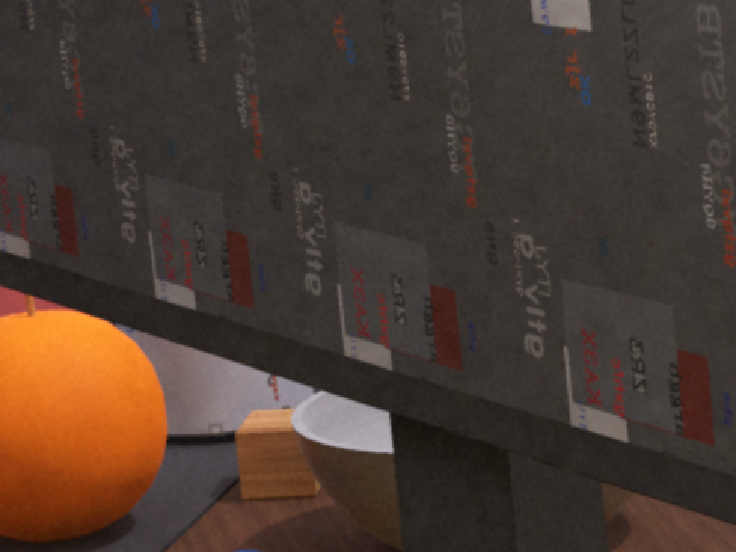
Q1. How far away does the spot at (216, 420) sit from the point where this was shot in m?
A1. Roughly 1.363 m.

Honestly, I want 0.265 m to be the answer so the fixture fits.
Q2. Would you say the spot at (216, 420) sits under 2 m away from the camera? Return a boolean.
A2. True

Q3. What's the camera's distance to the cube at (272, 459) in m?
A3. Roughly 1.294 m.

